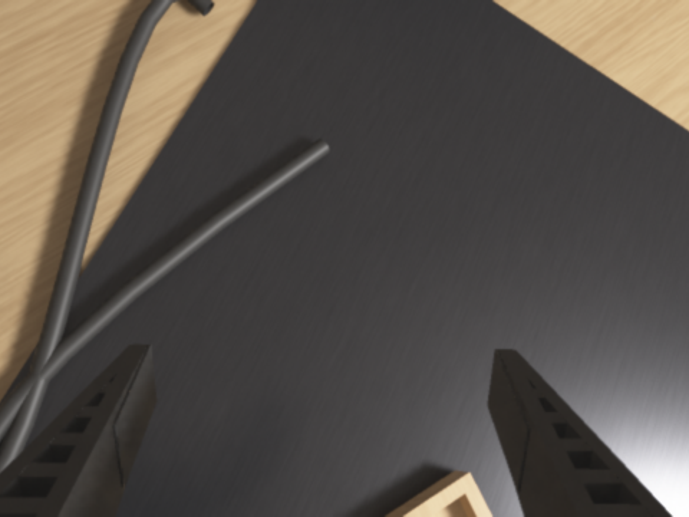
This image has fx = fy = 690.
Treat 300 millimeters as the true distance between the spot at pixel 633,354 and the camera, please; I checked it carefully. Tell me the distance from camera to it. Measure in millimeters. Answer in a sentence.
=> The camera is 300 millimeters from the spot at pixel 633,354.
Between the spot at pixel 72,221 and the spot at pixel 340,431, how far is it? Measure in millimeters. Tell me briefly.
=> Straight line: 121 millimeters.
